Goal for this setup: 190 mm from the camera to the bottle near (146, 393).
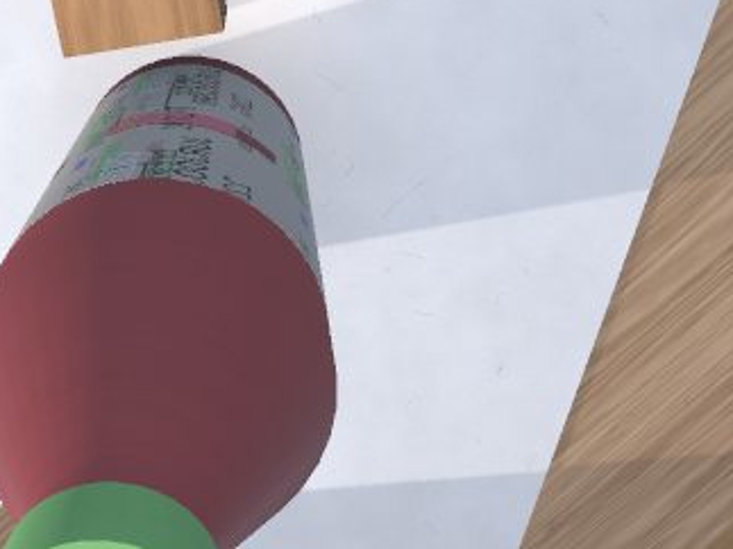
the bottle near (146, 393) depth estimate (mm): 164
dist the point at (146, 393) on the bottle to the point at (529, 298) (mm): 224
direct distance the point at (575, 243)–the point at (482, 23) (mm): 79
